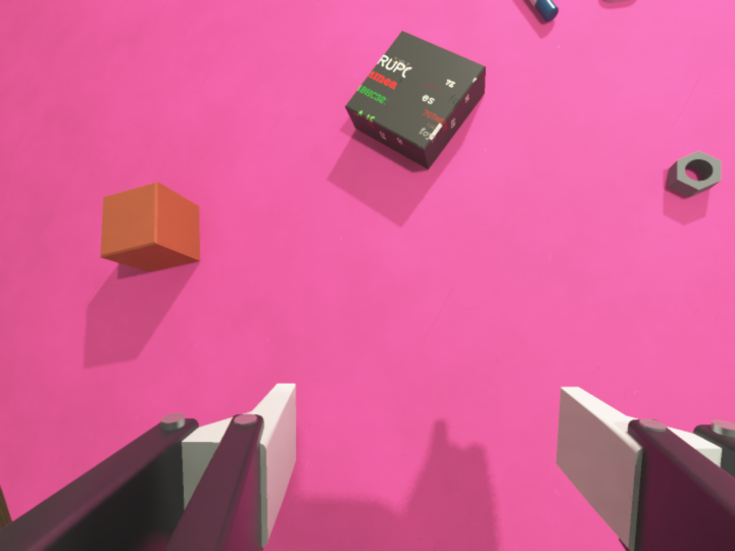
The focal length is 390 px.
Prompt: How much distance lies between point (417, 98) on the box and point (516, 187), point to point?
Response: around 8 centimeters

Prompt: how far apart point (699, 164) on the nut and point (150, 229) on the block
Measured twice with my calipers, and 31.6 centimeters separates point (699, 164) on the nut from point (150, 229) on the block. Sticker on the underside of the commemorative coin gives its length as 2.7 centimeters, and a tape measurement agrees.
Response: 31.6 centimeters

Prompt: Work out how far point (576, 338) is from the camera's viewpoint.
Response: around 21.1 centimeters

